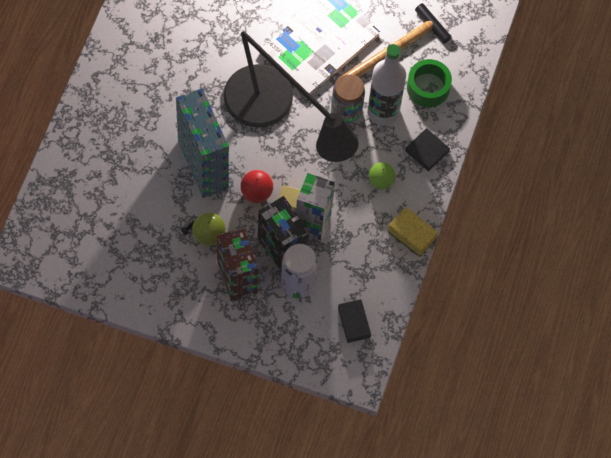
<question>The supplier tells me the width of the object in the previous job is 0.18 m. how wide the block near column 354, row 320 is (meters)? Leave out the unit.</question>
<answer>0.05</answer>
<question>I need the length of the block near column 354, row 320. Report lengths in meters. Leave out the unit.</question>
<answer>0.09</answer>
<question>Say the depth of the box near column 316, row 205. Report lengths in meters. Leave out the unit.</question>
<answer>4.39</answer>
